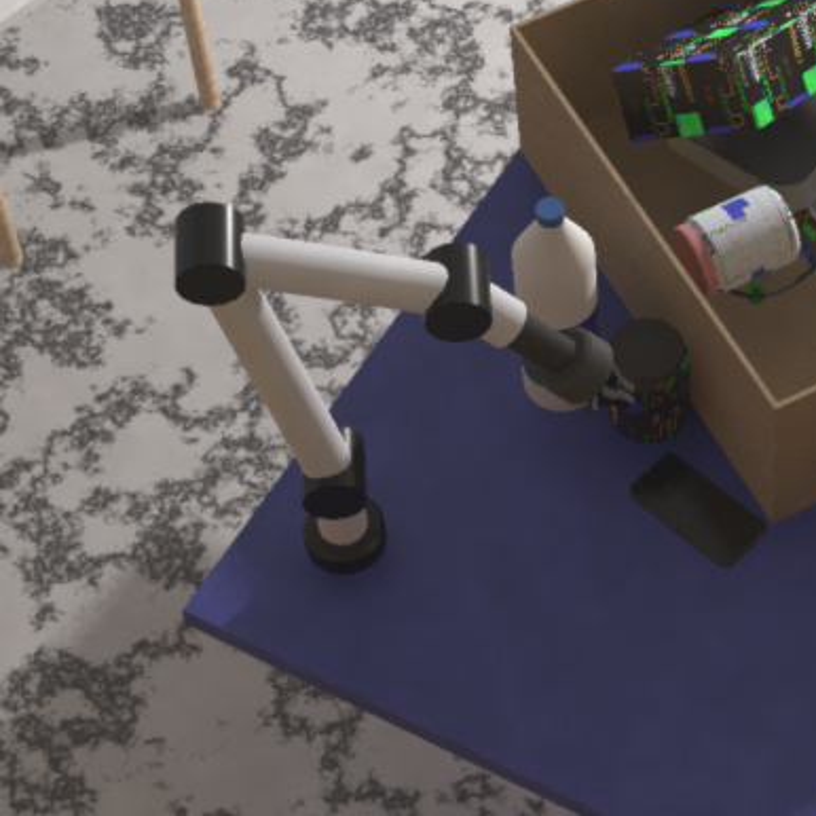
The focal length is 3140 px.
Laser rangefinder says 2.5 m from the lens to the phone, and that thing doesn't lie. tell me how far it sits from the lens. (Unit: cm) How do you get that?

Distance from the camera ~ 250.0 cm (your figure)
No estimate is needed, so the answer is 250.0 cm.
